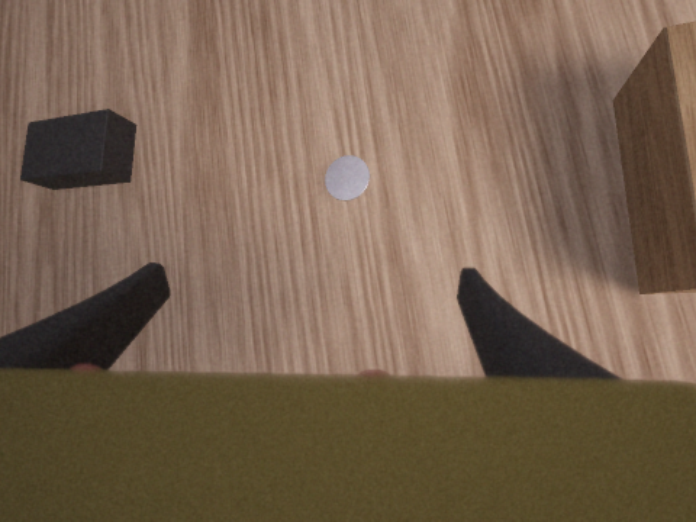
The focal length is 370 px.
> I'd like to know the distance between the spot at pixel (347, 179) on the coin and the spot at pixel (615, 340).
Approx. 5.8 inches
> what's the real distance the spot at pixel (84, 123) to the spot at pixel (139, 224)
Approx. 2.8 inches
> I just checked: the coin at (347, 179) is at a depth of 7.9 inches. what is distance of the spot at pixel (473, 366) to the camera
Approx. 6.7 inches
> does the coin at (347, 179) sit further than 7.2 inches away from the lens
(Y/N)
Y
